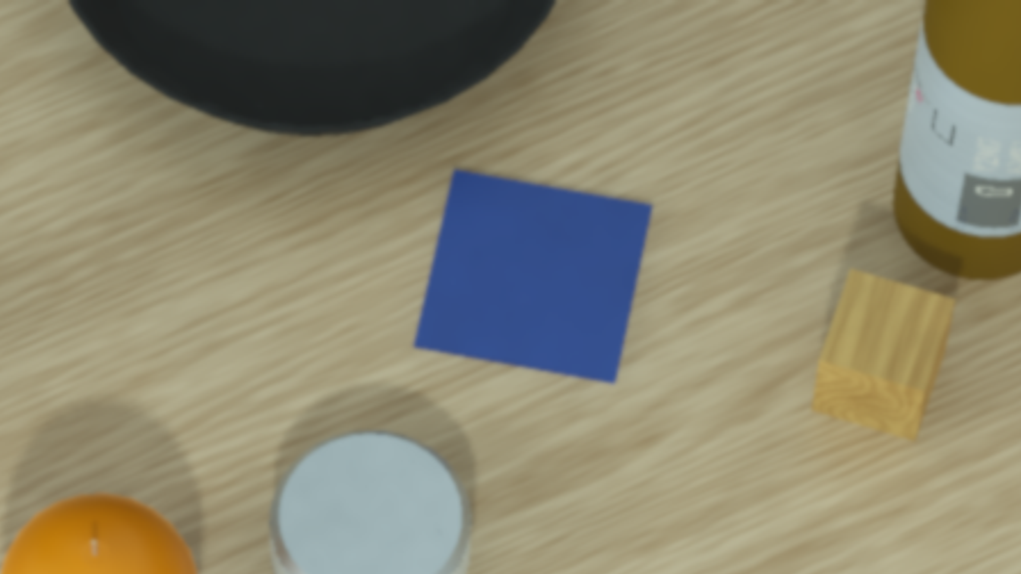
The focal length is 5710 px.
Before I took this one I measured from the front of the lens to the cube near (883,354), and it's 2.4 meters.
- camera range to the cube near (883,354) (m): 2.4
